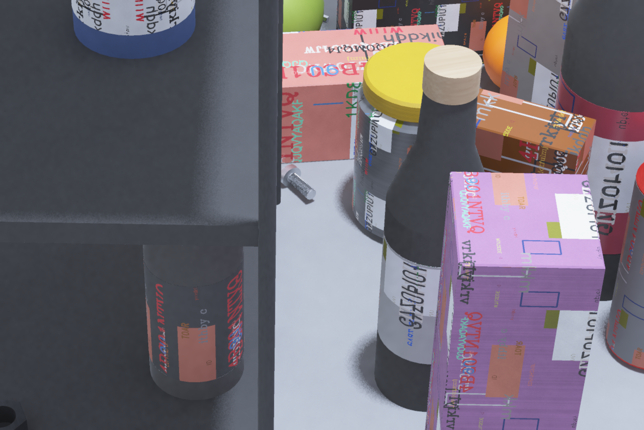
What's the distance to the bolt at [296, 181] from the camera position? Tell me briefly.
Around 112.6 cm.

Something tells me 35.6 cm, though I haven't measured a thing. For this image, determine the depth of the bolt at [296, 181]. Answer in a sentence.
Its depth is about 112.6 cm.

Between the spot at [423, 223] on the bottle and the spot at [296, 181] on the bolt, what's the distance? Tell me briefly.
Just about 24.8 cm.

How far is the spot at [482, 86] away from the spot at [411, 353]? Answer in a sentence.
I get 34.1 cm.

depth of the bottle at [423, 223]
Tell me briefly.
Somewhere near 89 cm.

